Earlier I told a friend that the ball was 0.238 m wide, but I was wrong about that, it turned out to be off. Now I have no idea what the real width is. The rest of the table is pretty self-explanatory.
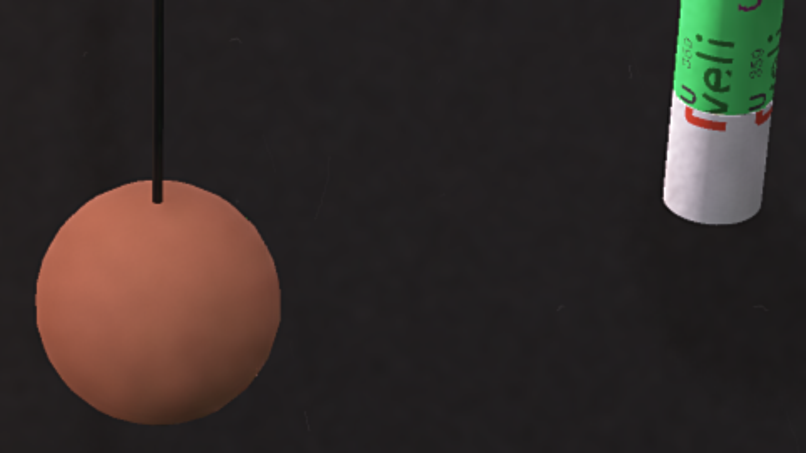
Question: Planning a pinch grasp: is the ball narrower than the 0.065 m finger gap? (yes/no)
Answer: yes

